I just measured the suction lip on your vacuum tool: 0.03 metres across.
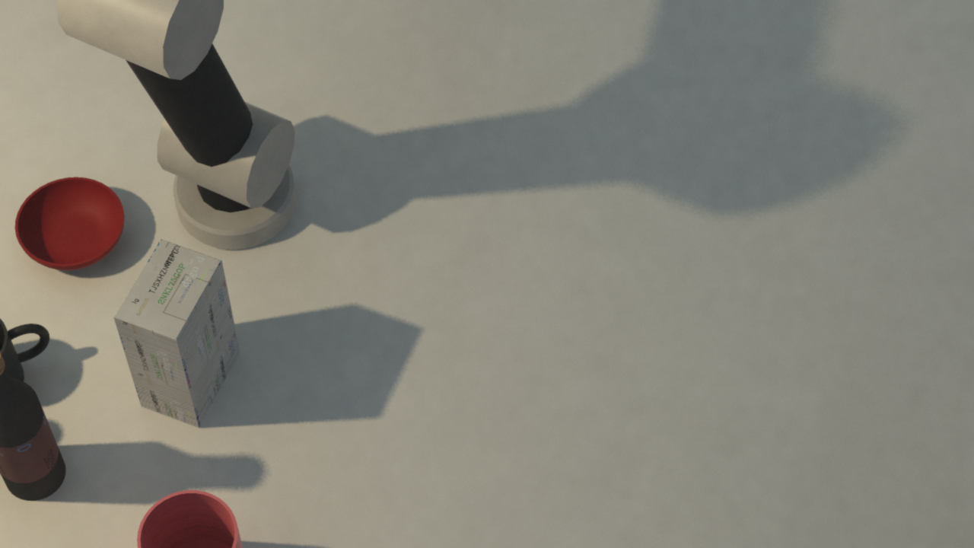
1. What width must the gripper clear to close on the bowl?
0.11 metres
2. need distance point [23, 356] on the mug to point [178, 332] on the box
0.25 metres
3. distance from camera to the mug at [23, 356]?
1.76 metres
